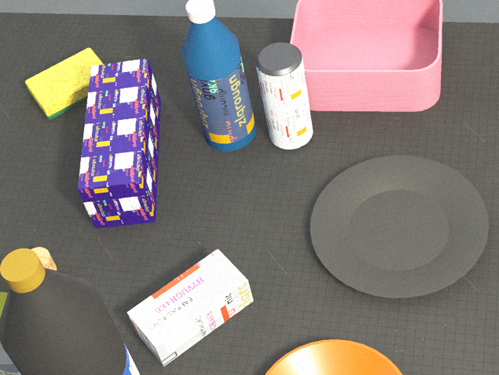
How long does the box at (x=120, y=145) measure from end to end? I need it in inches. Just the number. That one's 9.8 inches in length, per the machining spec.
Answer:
9.8
